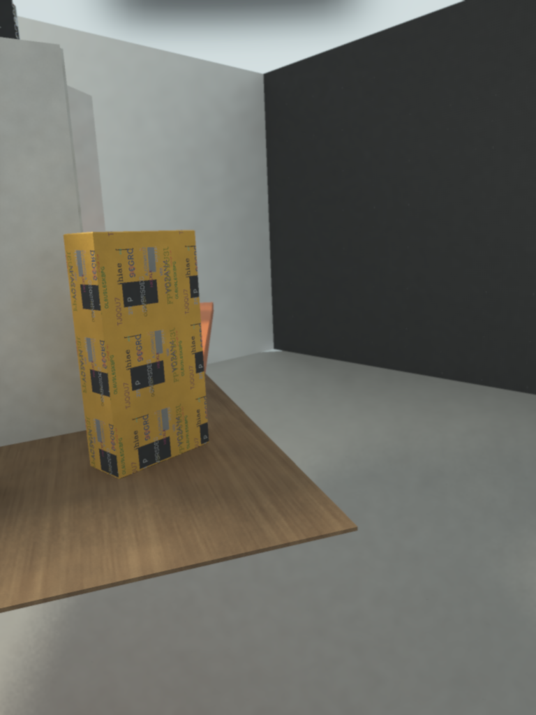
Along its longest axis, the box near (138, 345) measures 176 millimetres.
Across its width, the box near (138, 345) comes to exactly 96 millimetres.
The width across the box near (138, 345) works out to 96 millimetres.
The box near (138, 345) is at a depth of 390 millimetres.
